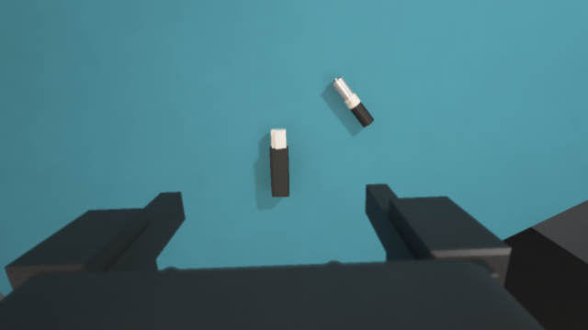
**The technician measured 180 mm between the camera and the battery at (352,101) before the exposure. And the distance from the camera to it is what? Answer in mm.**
180 mm

